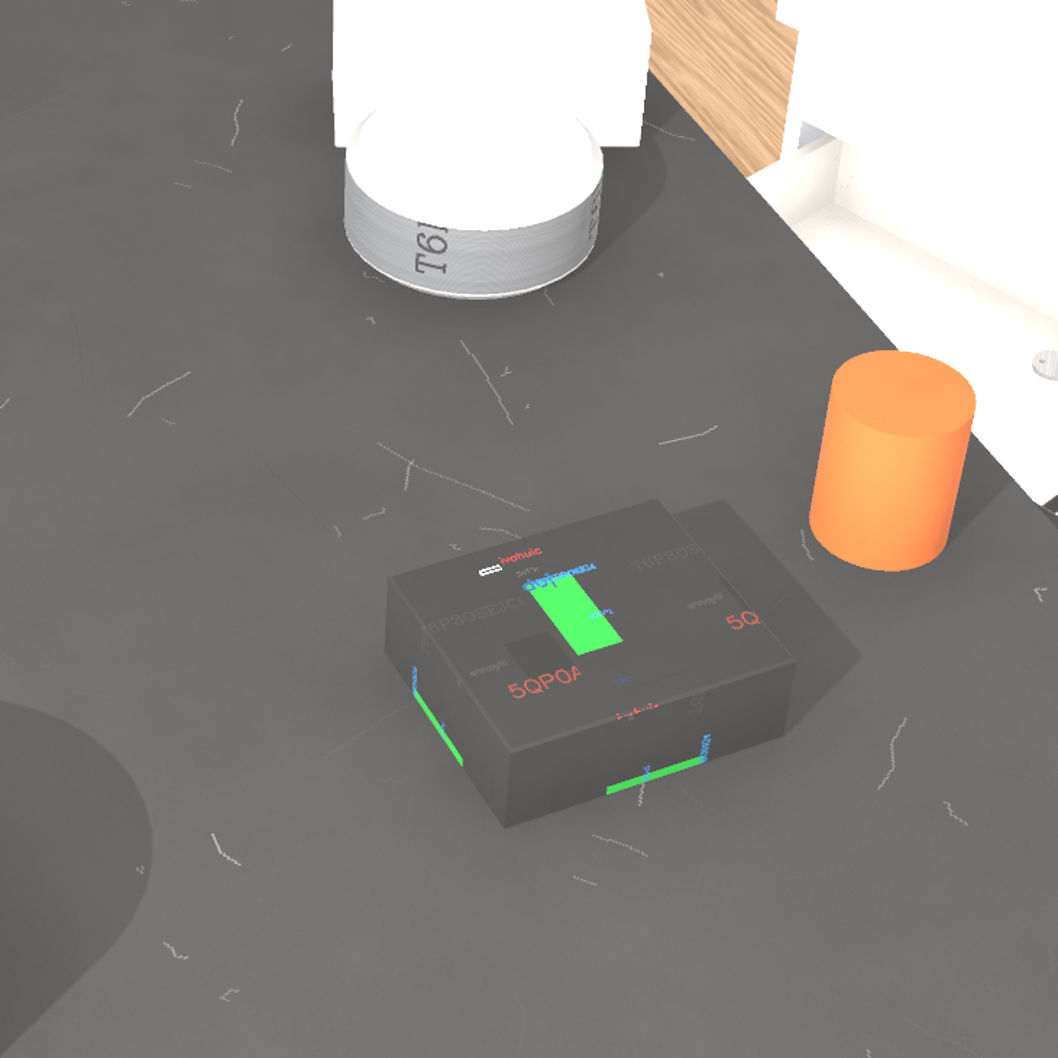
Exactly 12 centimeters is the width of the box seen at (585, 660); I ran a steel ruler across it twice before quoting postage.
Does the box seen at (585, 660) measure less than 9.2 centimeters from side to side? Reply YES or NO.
NO
